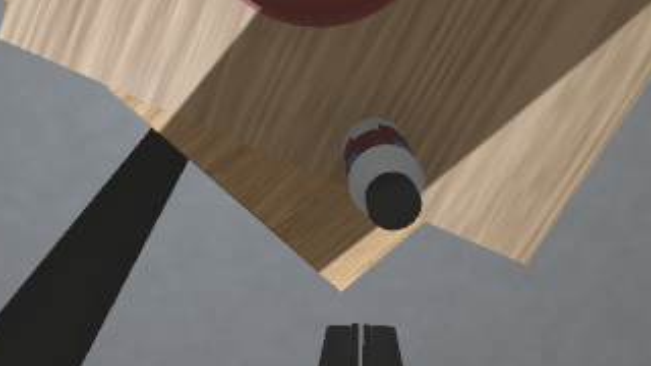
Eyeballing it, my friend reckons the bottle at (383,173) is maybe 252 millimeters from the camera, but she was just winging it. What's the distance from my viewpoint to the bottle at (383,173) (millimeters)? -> 304 millimeters.
